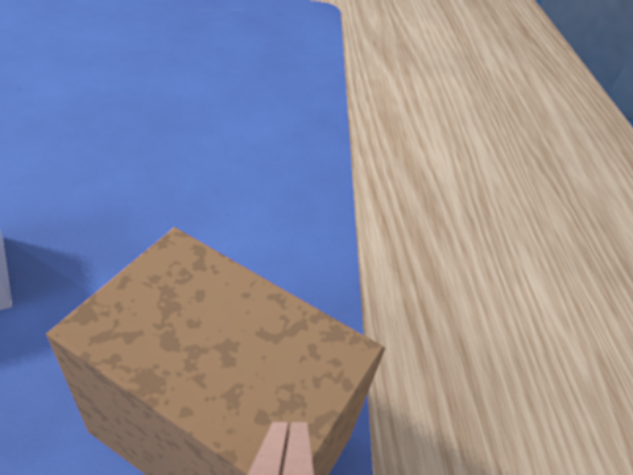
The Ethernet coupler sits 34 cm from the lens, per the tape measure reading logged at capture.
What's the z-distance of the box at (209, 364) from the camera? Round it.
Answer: 13 cm.
